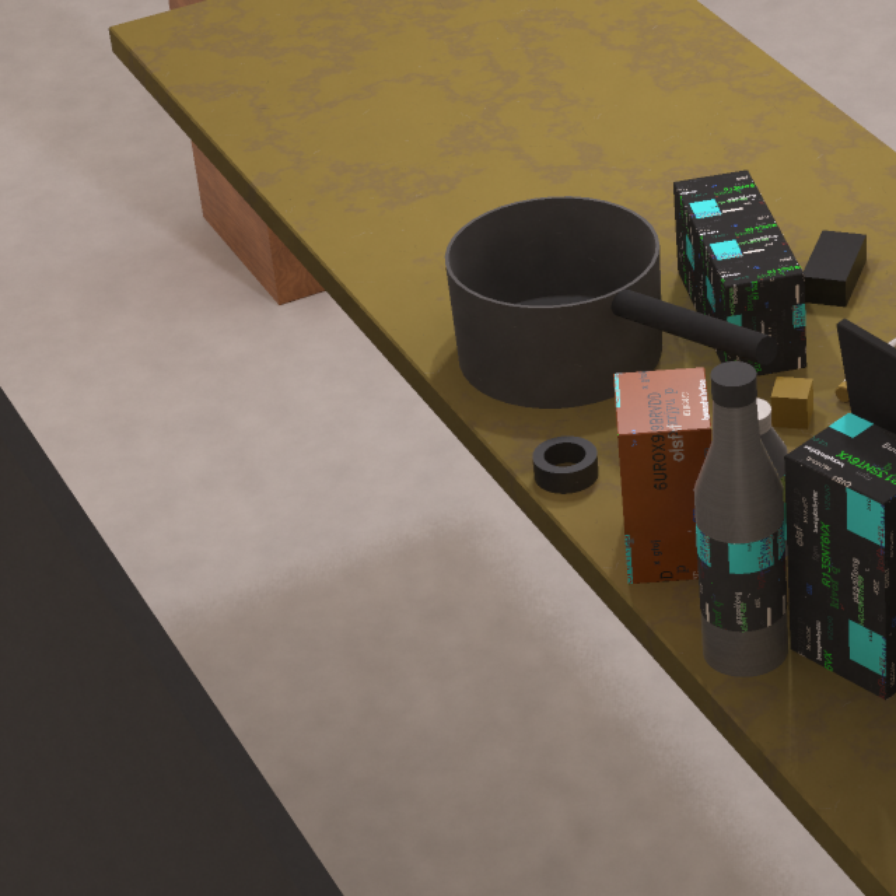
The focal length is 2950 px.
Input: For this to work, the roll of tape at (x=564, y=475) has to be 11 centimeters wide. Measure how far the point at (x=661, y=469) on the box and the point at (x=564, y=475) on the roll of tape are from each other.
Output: 16 centimeters
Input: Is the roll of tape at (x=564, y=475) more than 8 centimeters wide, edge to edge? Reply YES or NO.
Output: NO
